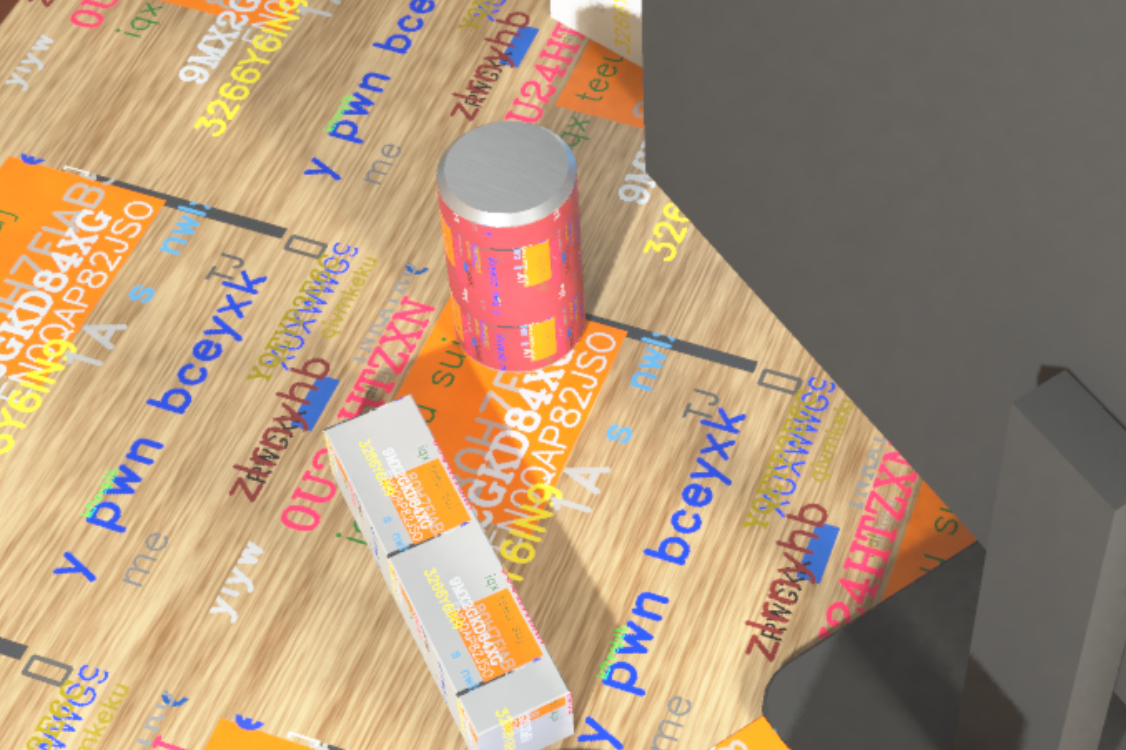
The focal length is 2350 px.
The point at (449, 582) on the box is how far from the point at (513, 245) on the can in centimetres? around 15.7 cm
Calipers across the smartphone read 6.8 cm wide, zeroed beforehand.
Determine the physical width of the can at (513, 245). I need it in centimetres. around 6.3 cm
